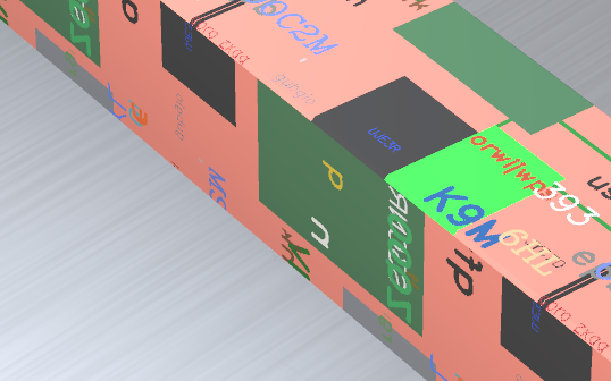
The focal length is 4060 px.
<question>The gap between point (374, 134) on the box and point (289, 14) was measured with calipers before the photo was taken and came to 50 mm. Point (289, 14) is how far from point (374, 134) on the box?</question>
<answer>50 mm</answer>
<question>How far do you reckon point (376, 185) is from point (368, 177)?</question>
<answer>3 mm</answer>
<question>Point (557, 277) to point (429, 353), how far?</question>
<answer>52 mm</answer>
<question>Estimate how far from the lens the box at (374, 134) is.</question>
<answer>903 mm</answer>
